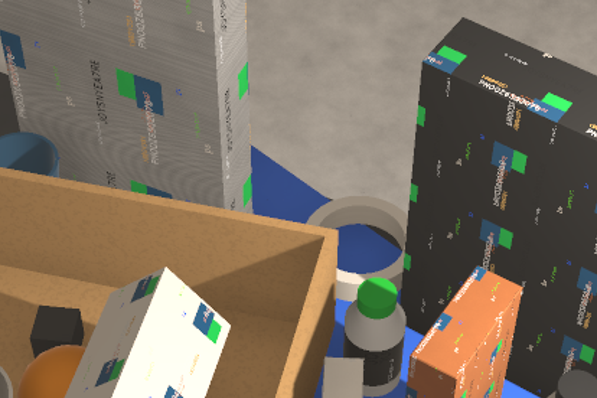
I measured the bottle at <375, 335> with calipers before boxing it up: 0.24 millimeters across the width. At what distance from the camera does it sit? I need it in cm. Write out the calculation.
0.24 millimeters can't be right, so I'll go by the picture.
Physical span ≈ 4.5 cm
Endpoints: (343, 334), (402, 339)
Span in the image = √((402 - 343)² + (339 - 334)²) = 59 px
Focal length ≈ 1470 px
Distance from the camera = focal length · physical span / span in the image = 1470 · 4.5 / 59 = 112.1 cm
